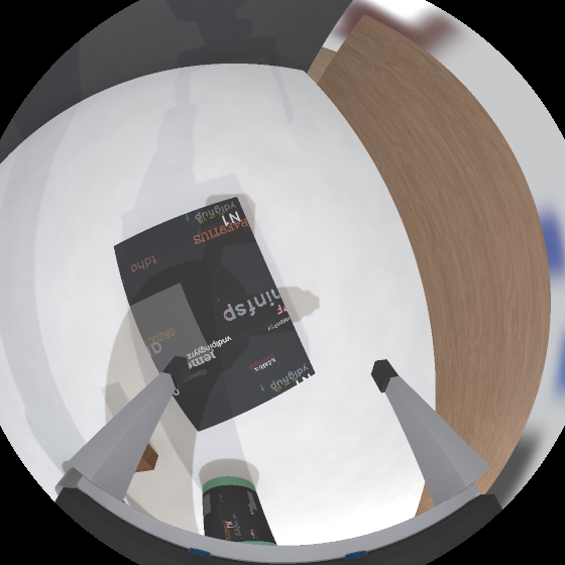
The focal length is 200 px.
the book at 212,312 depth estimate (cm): 15.3
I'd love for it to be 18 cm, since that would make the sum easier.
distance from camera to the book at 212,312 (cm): 15.3
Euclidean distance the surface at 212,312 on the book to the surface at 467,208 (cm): 37.9
